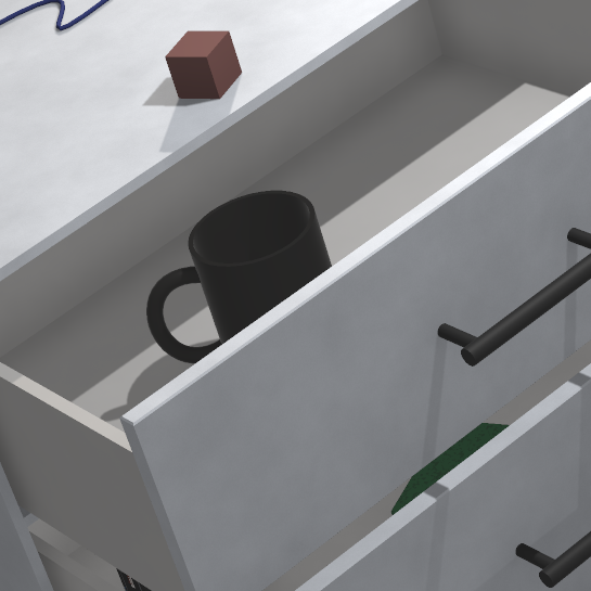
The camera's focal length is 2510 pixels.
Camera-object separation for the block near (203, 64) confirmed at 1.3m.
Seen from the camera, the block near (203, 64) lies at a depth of 1.3m.
